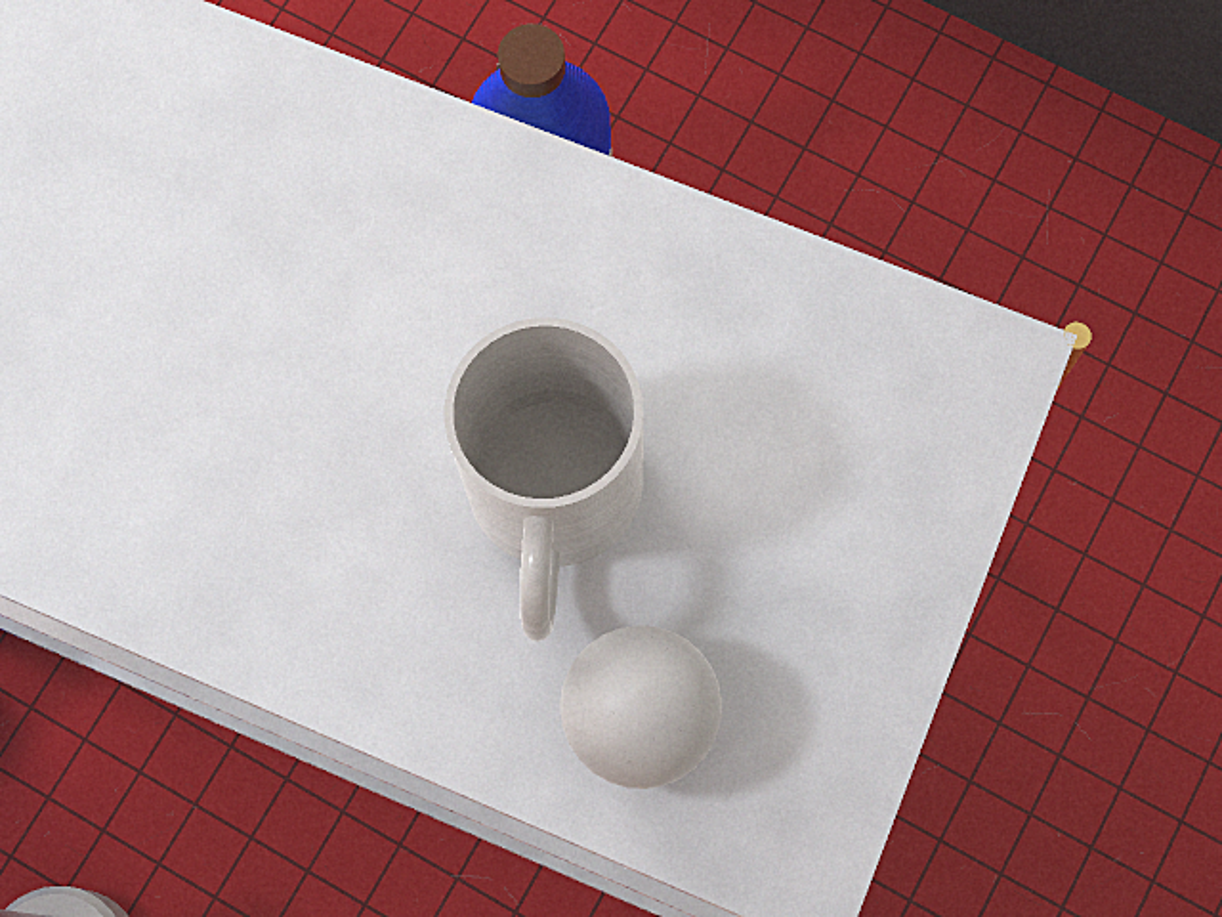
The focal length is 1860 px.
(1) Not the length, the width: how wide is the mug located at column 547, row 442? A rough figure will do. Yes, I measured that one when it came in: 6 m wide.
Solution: It looks closer to 6 cm, so I'd double-check that 6 m.
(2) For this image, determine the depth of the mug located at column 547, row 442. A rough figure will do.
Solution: 71 cm
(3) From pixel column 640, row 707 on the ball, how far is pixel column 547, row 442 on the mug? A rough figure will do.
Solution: 13 cm
